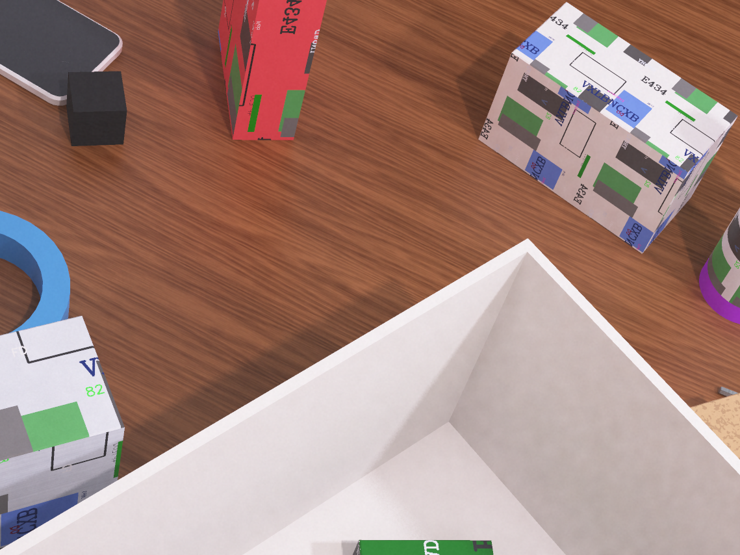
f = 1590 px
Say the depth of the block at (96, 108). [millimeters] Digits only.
960
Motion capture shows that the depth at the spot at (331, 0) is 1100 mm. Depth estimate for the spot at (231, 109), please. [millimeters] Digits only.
1011
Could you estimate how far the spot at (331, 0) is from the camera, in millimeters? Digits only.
1100
